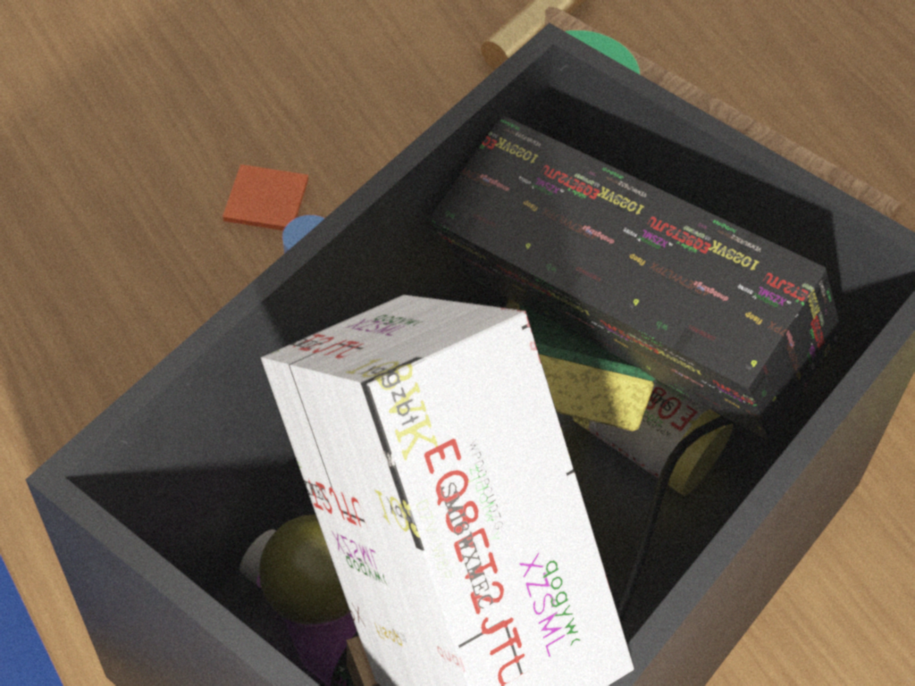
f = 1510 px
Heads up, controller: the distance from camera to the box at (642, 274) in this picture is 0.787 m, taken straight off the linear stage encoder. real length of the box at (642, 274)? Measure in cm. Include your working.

Distance from the camera = 78.7 cm (given)
Edges: (462, 171), (818, 366)
Size in the image = sqrt((818 - 462)^2 + (366 - 171)^2) = 406 px
Actual size = distance from the camera * size in the image / focal length = 78.7 * 406 / 1510 = 21.2 cm
